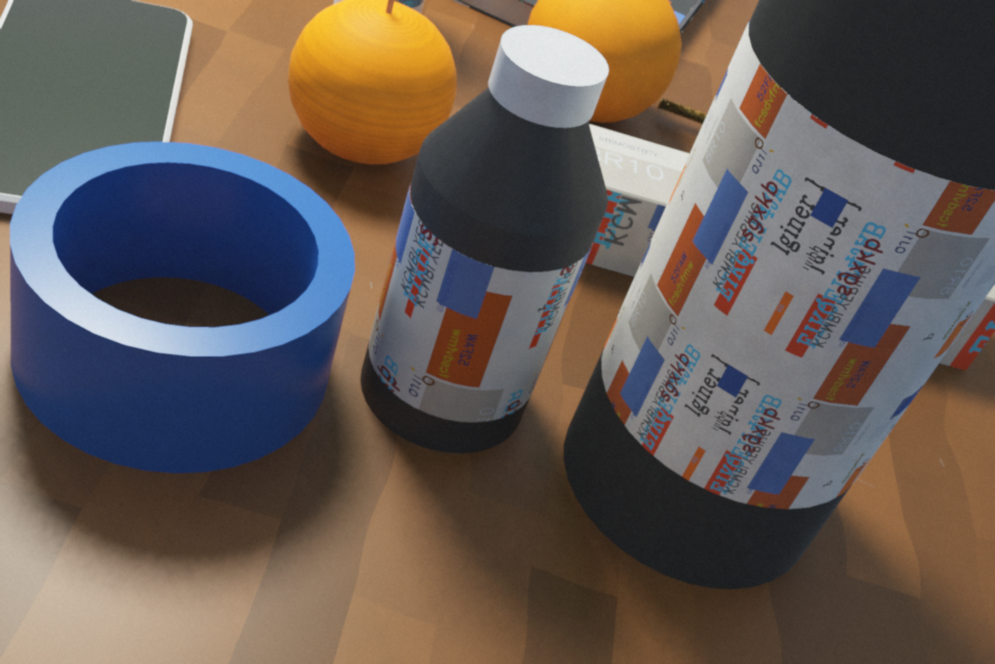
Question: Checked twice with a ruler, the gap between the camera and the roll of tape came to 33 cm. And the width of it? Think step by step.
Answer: Distance = 33.0 cm (as stated)
Endpoints: (10, 307), (345, 307)
Span in the image = 345 - 10 = 335 px
Focal length ~ 1170 px
Physical span = distance * span in the image / focal length = 33.0 * 335 / 1170 = 9.4 cm
